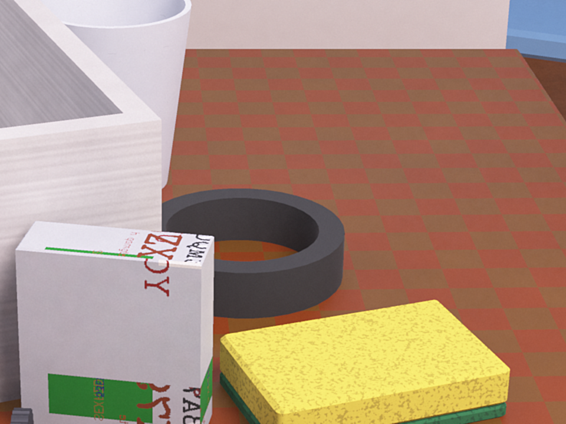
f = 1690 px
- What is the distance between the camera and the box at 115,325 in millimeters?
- Roughly 673 millimetres.
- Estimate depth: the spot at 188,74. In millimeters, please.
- About 1115 millimetres.
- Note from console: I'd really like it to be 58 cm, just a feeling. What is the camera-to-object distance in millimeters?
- Somewhere near 1115 millimetres.
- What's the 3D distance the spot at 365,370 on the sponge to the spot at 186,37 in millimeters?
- Roughly 272 millimetres in a straight line.
